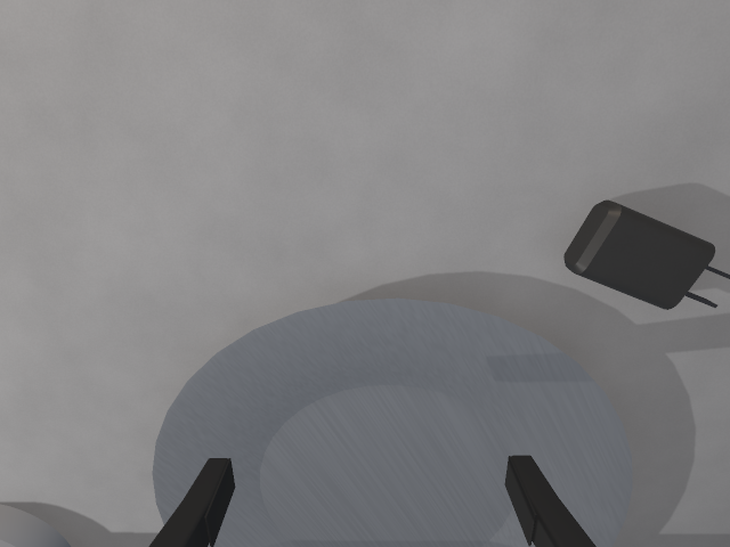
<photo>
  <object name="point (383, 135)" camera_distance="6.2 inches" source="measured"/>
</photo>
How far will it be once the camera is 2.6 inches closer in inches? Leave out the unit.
3.6

